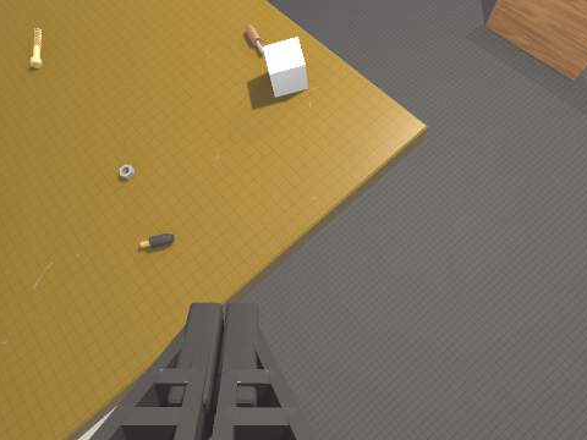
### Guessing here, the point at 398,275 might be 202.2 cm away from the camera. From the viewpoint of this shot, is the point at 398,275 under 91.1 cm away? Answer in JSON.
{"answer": false}

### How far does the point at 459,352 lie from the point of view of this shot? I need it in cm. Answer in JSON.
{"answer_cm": 113.7}

